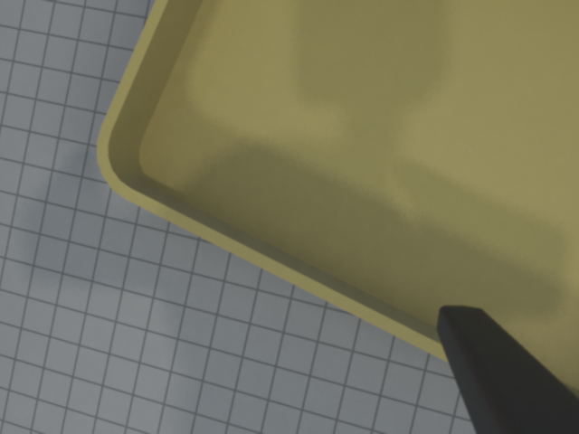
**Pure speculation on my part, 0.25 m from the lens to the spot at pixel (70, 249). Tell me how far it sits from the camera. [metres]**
0.258 m

